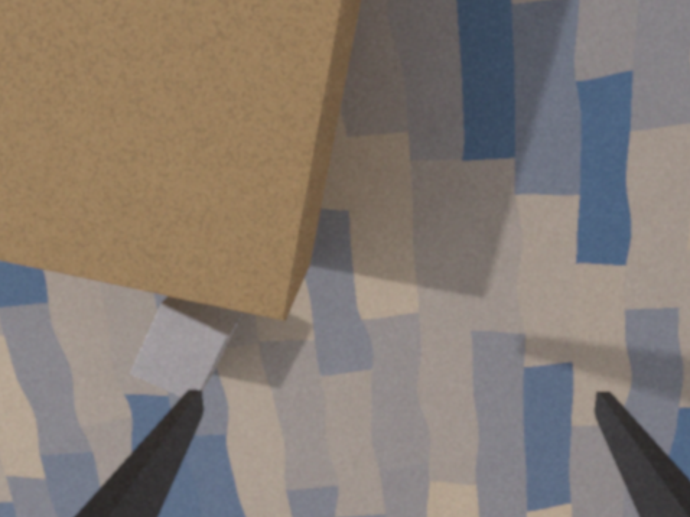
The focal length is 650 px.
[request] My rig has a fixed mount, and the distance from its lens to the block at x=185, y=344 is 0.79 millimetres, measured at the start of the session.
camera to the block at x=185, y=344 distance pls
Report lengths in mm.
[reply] Roughly 216 millimetres. The 0.79 millimetres figure must have the wrong number or unit.
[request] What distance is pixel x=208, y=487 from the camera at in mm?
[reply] 258 millimetres
